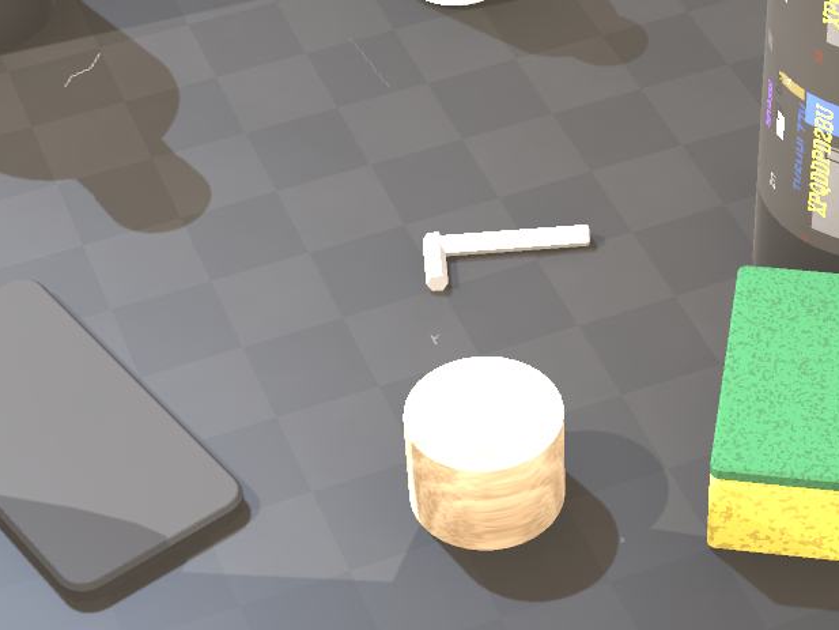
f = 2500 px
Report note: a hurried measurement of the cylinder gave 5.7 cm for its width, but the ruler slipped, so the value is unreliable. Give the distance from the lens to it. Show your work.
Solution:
Actual size ≈ 5.1 cm
Edge pixels: (407, 454), (563, 451)
Apparent size = √((563 - 407)² + (454 - 451)²) = 156 px
Distance from the camera = focal length × actual size / apparent size = 2500 × 5.1 / 156 = 81.7 cm
